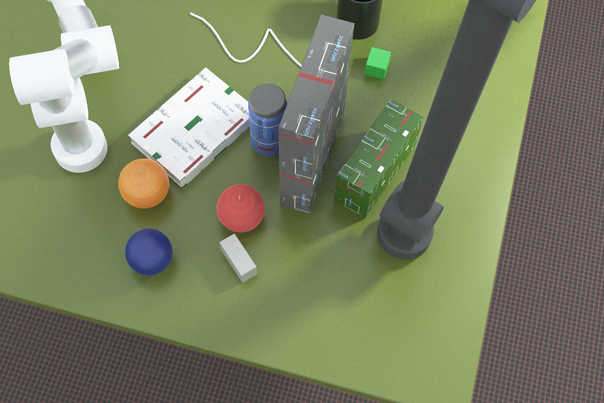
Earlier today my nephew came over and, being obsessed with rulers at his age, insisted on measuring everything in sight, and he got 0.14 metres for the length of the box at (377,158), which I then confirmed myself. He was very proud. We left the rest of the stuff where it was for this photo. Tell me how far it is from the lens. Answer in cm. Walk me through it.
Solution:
Physical span ≈ 14.0 cm (as stated)
Opposite edges: (344, 205), (410, 110)
Span in pixels = √((410 - 344)² + (205 - 110)²) = 116 px
Focal length ≈ 860 px
Distance = focal length · physical span / span in pixels = 860 · 14.0 / 116 = 103.8 cm
